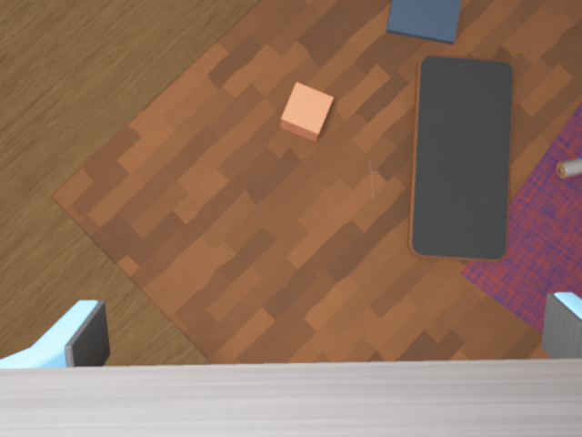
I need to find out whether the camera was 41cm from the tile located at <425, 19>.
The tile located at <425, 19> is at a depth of 45.4cm.
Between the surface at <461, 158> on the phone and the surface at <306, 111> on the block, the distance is 12.8cm.
